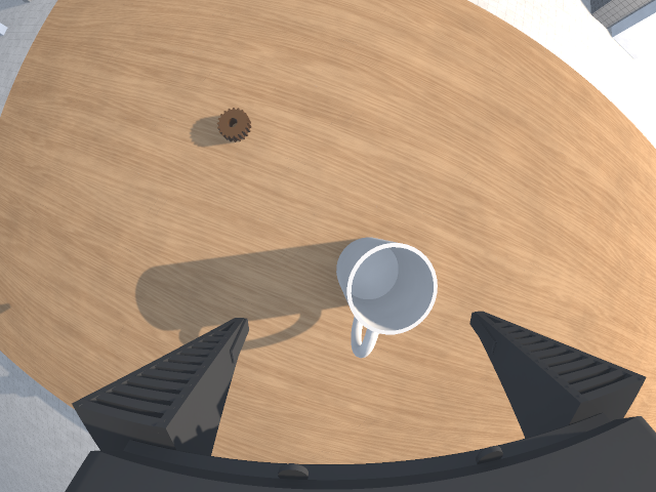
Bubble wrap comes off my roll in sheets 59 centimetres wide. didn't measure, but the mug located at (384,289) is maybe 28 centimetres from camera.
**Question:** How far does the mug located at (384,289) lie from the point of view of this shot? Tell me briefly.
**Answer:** The depth of the mug located at (384,289) is 32.5 centimetres.

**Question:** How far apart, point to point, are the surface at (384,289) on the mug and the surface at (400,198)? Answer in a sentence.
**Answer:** Measured point to point, the surface at (384,289) on the mug and the surface at (400,198) are 9.5 centimetres apart.

